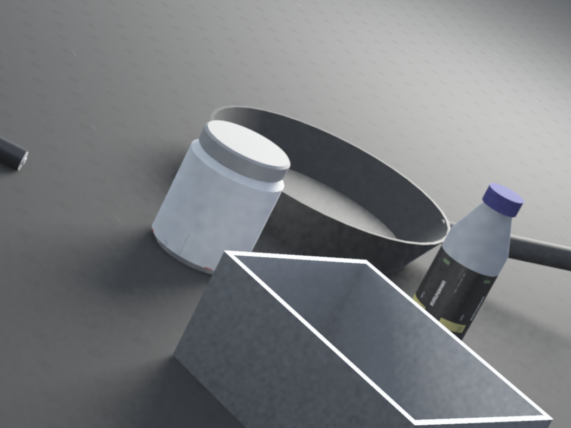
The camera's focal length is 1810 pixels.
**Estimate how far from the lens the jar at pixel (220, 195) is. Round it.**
about 137 centimeters

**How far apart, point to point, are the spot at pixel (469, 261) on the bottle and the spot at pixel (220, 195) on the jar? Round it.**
about 20 centimeters

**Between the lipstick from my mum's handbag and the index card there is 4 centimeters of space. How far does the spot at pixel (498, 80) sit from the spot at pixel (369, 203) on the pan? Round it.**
about 85 centimeters

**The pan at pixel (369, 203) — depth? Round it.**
about 171 centimeters

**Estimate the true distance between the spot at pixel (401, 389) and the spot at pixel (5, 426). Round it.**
about 34 centimeters

